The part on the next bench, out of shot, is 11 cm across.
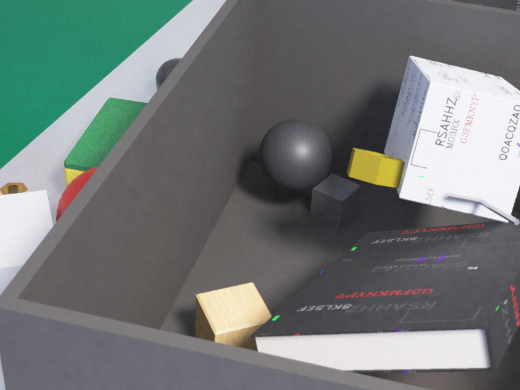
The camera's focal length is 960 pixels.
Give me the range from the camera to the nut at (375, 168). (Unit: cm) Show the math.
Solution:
Physical size ≈ 1.9 cm
Edge pixels: (371, 182), (379, 153)
Size in the image = √((379 - 371)² + (182 - 153)²) = 30 px
Distance from the camera = focal length · physical size / size in the image = 960 · 1.9 / 30 = 60.8 cm
